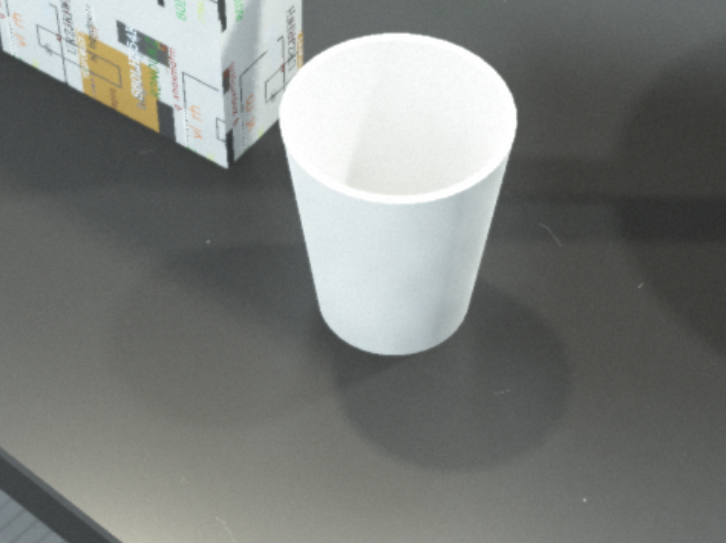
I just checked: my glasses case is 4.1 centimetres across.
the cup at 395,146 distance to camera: 84.8 centimetres
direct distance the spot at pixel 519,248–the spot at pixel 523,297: 2.5 centimetres
